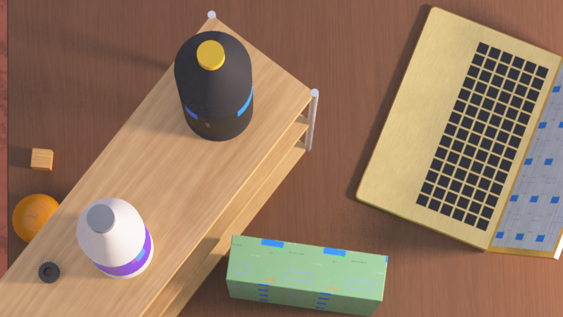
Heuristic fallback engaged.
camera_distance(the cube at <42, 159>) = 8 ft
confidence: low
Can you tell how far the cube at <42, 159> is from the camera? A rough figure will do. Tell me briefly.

That's 9 ft.

